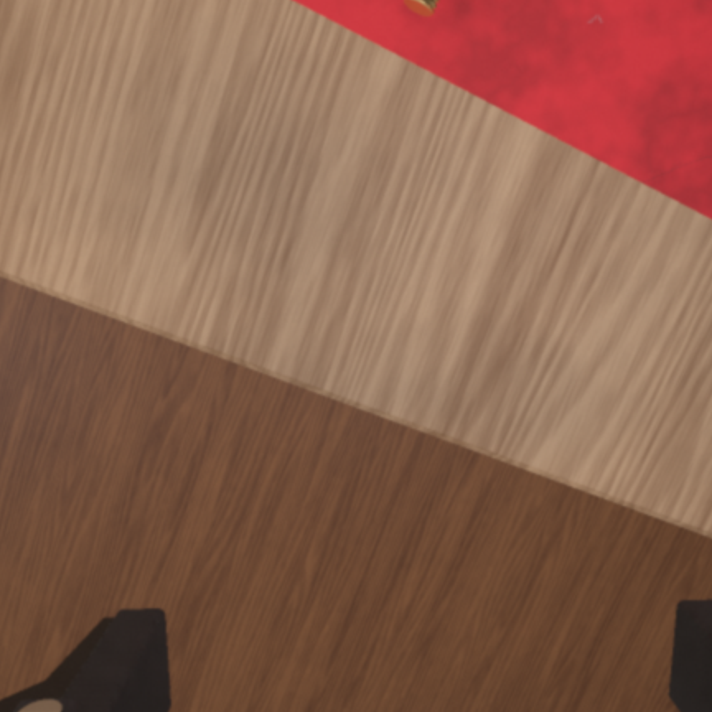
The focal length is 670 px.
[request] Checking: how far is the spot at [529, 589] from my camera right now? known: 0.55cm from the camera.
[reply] 0.55cm can't be right. It looks like about 96.4cm.
